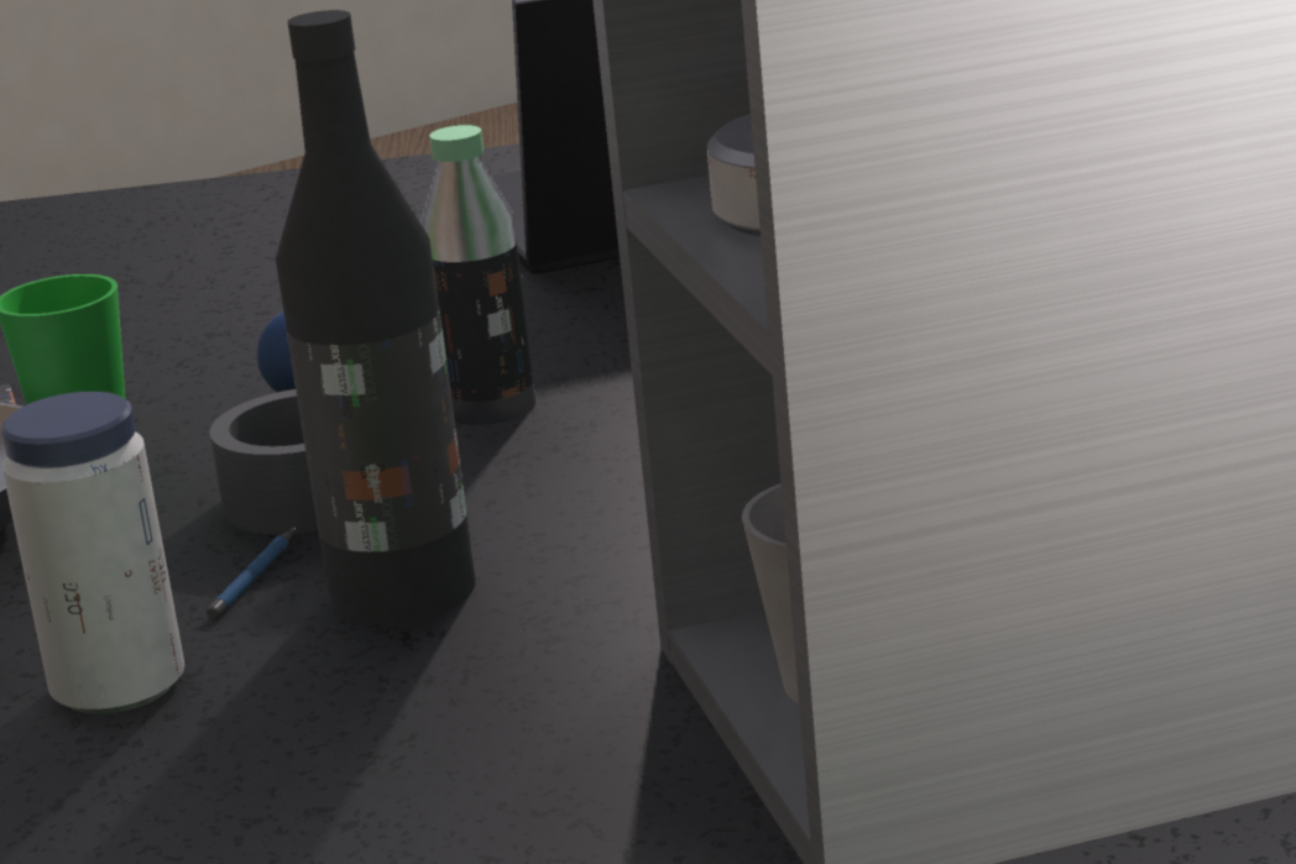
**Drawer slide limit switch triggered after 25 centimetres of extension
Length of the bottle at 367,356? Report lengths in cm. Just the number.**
30.6

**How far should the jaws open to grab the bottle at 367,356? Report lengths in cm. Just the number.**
7.5

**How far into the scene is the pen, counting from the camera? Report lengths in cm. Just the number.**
131.8

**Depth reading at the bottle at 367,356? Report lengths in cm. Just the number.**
120.9

